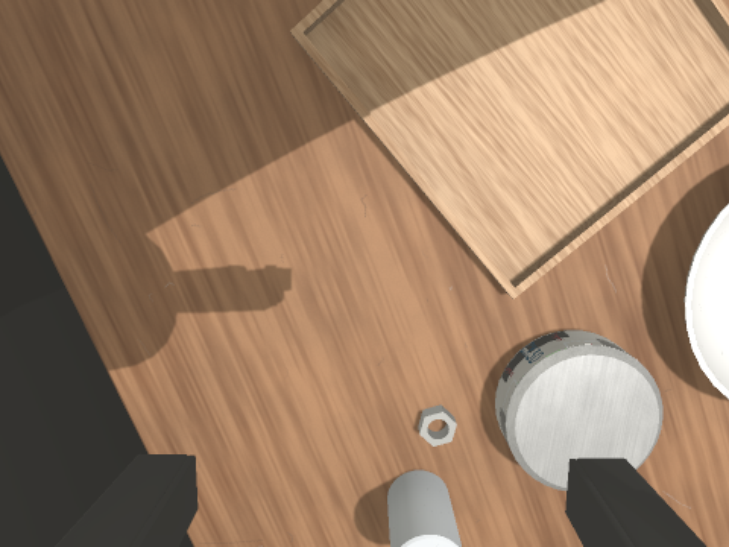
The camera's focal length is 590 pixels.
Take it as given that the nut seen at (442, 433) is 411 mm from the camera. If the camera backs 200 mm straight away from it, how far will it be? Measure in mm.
611 mm

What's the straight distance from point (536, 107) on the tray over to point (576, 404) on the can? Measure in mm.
188 mm

